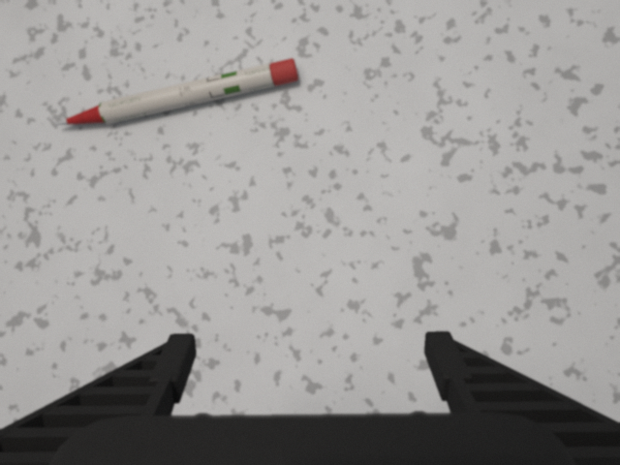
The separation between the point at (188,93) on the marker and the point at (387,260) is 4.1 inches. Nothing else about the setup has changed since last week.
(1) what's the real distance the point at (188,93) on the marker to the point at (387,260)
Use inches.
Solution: 4.1 inches
